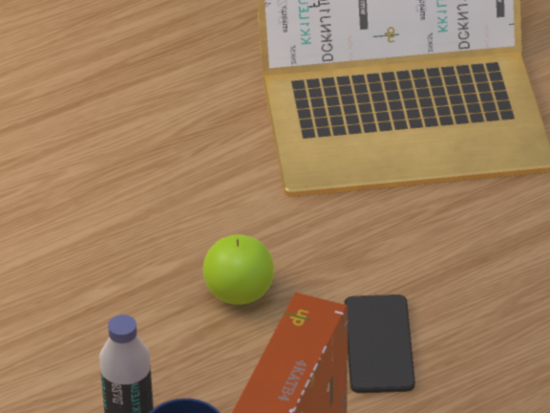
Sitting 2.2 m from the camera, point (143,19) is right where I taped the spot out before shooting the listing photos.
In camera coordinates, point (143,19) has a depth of 2.2 m.
